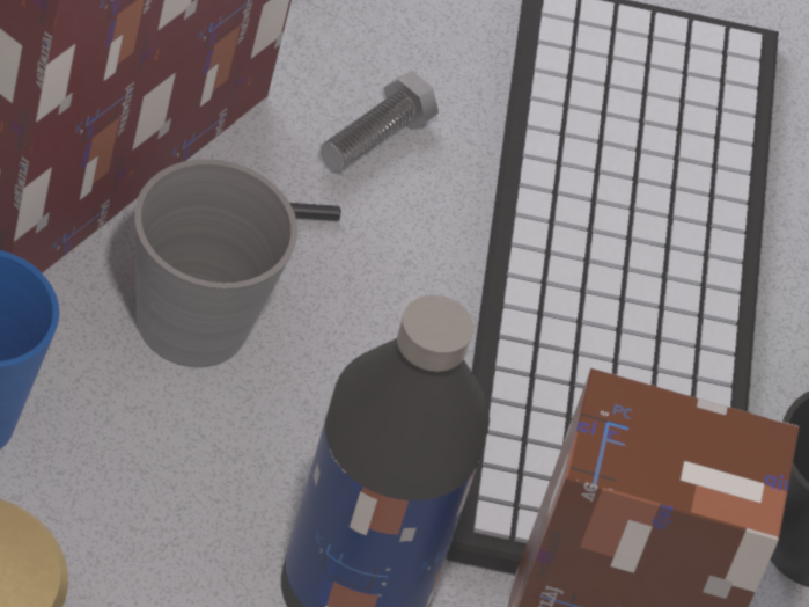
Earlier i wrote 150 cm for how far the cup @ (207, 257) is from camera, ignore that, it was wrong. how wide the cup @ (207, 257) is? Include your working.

Distance ~ 197.3 cm
Opposite edges: (135, 264), (287, 261)
Size in pixels = sqrt((287 - 135)**2 + (264 - 261)**2) = 152 px
Focal length ~ 4310 px
Actual size = distance * size in pixels / focal length = 197.3 * 152 / 4310 = 7.0 cm
